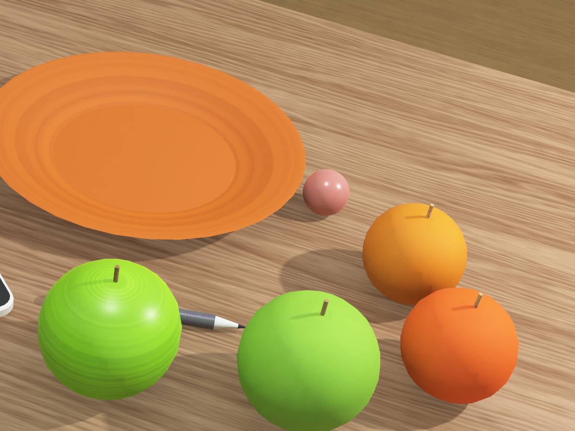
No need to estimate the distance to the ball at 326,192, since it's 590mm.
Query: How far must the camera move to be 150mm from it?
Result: 440mm
